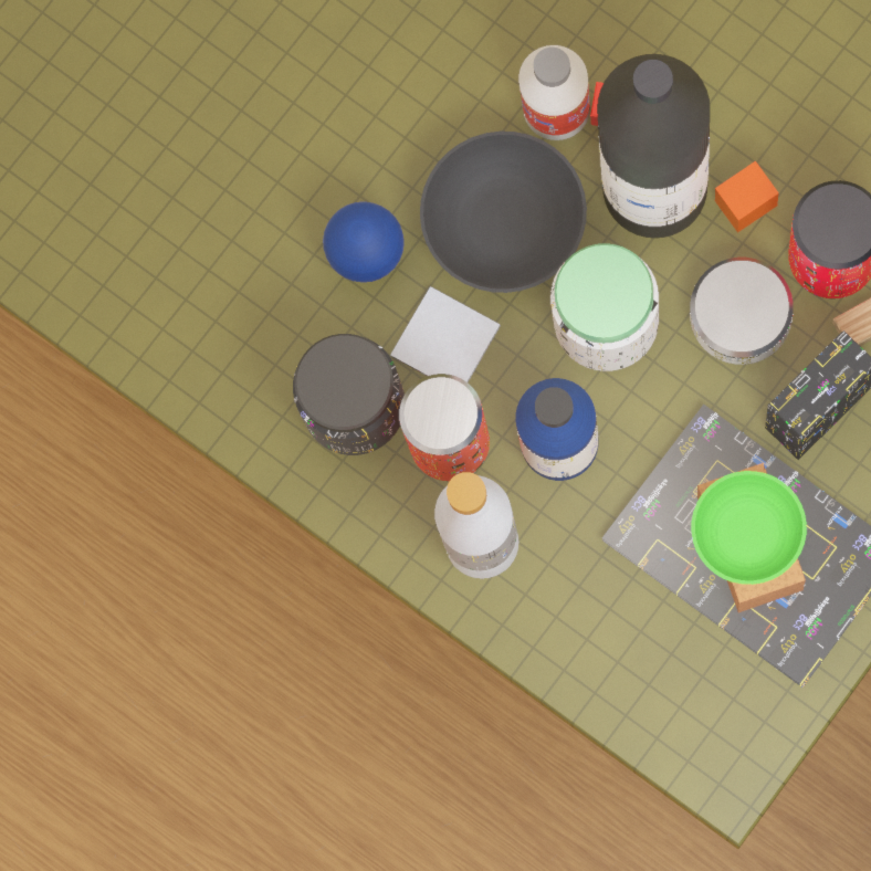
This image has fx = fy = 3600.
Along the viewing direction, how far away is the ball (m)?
2.94 m

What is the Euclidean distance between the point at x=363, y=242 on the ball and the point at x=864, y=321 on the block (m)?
0.42 m

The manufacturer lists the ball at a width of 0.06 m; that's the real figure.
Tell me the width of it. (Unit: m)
0.06 m

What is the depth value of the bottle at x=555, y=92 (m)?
2.7 m

